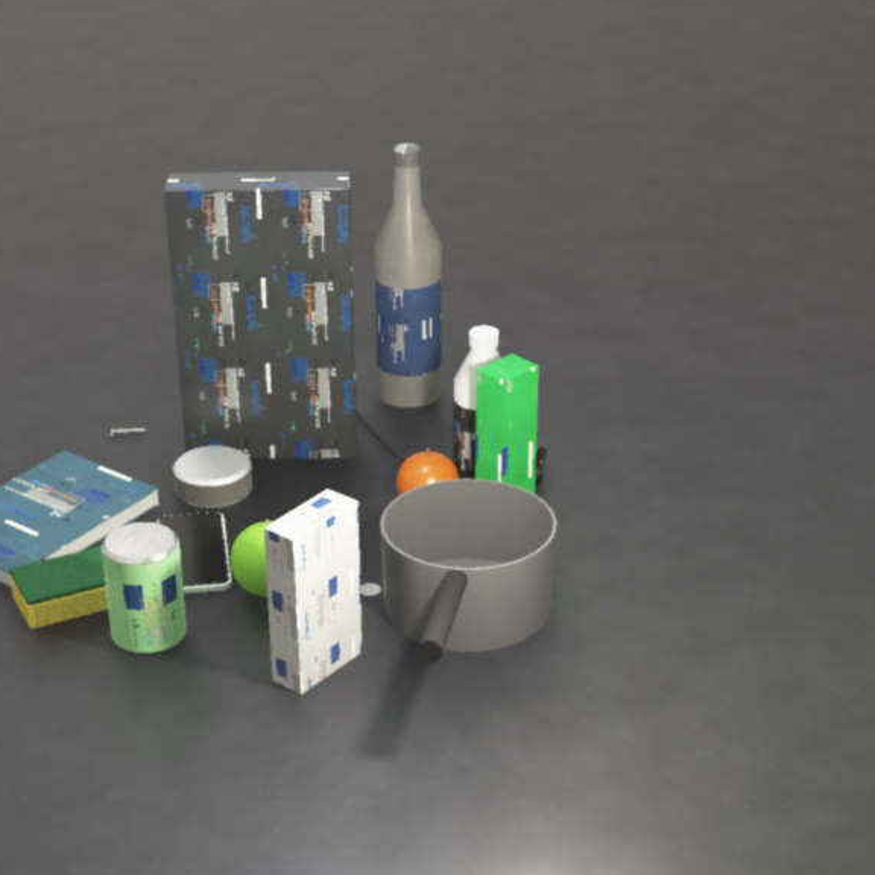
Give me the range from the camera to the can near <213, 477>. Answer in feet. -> 6.9 ft
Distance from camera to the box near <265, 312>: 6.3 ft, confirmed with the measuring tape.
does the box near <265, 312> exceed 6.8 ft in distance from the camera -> no
